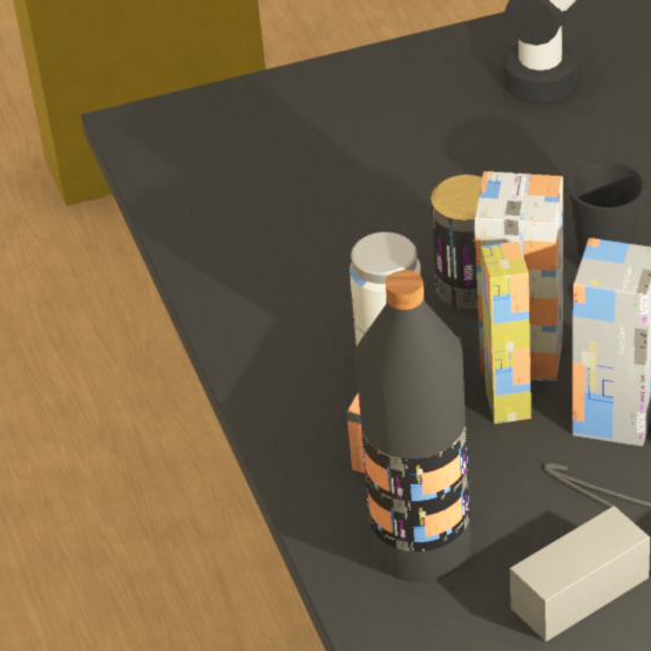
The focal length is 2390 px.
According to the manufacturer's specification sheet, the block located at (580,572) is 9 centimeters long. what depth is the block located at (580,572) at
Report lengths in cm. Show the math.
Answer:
Real size = 9.0 cm, as given
Opposite edges: (516, 612), (643, 532)
Size in pixels = √((643 - 516)² + (612 - 532)²) = 150 px
Depth = focal length × real size / size in pixels = 2390 × 9.0 / 150 = 143.4 cm
